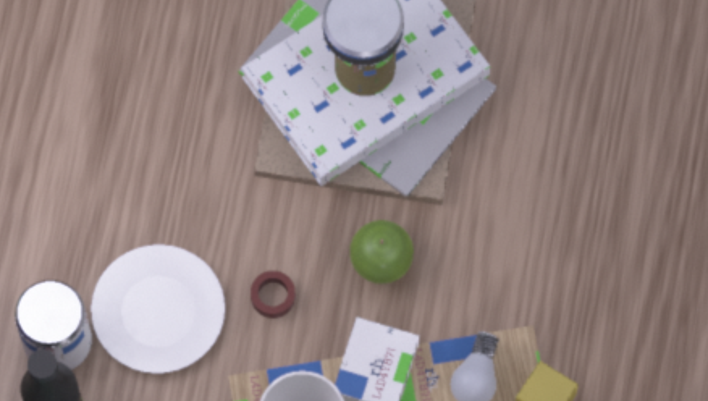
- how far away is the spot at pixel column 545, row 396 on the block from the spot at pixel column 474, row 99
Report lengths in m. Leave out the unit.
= 0.35
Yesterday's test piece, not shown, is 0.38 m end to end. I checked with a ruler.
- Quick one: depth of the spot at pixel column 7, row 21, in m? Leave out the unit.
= 4.04
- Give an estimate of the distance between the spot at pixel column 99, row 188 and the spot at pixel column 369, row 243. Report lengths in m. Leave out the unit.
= 0.31
